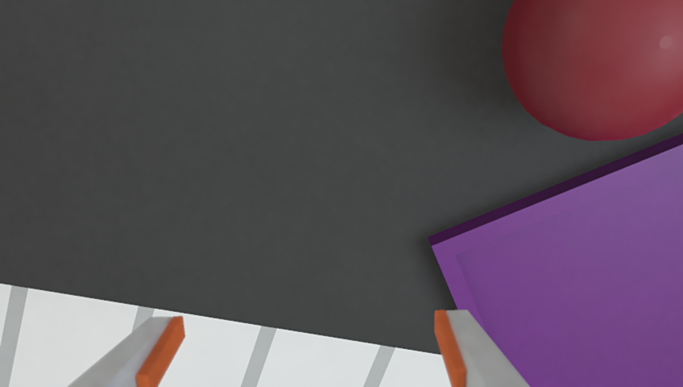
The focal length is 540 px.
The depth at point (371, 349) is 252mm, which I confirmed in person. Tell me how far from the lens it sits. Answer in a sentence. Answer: The depth of point (371, 349) is 252mm.
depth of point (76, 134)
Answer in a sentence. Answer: The camera is separated from point (76, 134) by 219mm.
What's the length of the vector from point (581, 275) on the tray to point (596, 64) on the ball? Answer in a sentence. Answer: The 3D distance between point (581, 275) on the tray and point (596, 64) on the ball comes to 116mm.
